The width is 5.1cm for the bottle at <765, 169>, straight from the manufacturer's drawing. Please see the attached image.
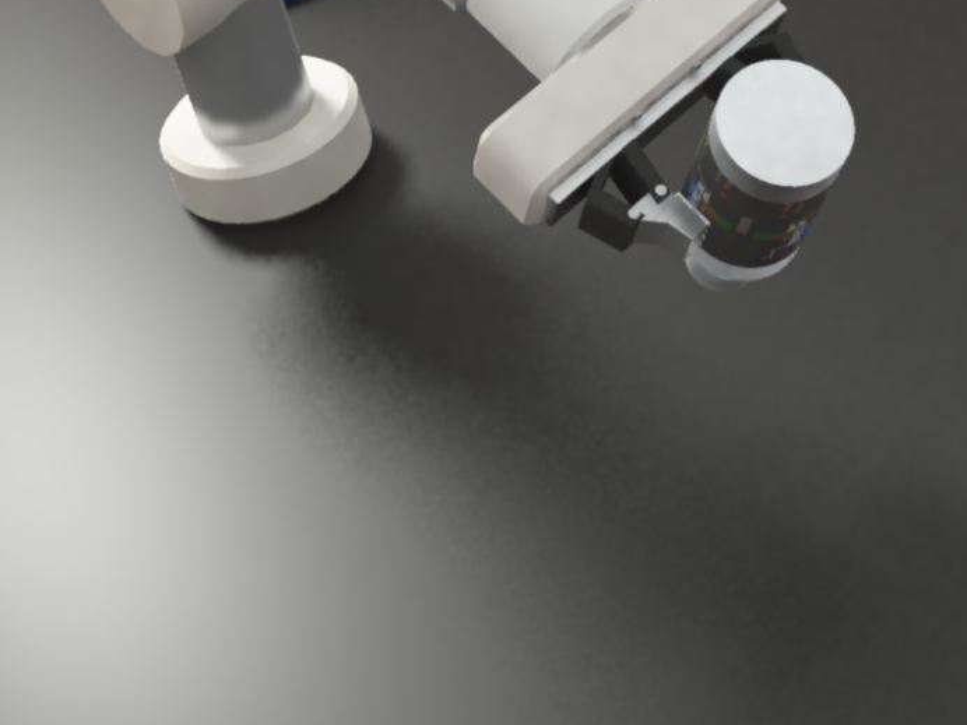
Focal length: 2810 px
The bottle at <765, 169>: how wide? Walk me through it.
True size = 5.1 cm (your figure)
No estimate is needed, so the answer is 5.1 cm.
